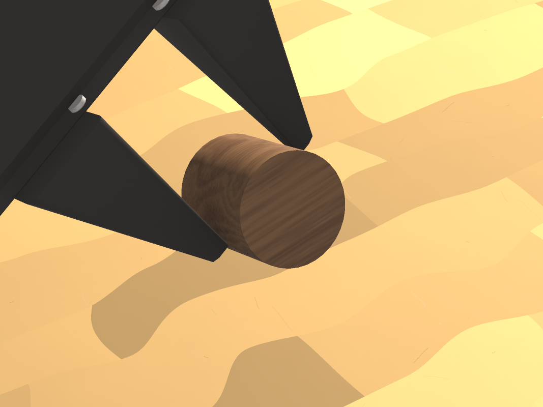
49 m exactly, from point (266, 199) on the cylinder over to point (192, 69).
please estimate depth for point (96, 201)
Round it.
Approximately 0.46 m
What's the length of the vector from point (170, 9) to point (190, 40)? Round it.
Approximately 0.01 m
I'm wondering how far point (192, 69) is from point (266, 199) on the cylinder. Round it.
That 49 m doesn't fit this picture. I'd estimate 0.82 m.
